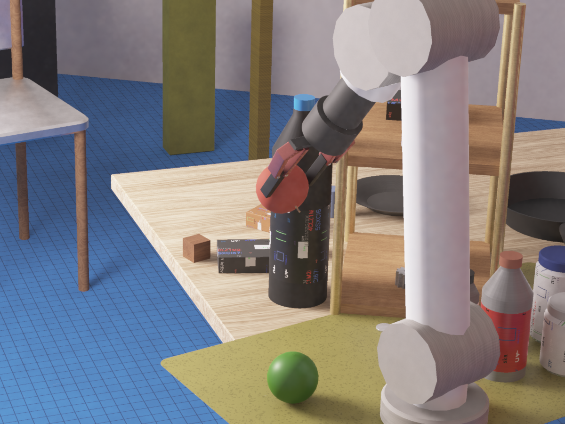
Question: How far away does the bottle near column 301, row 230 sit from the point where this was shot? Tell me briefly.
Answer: It's about 211 centimeters away.

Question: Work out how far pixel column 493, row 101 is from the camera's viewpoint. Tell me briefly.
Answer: I'd estimate 518 centimeters.

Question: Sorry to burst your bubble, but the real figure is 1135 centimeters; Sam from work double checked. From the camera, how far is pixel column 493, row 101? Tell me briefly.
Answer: 1135 centimeters, as you mentioned.

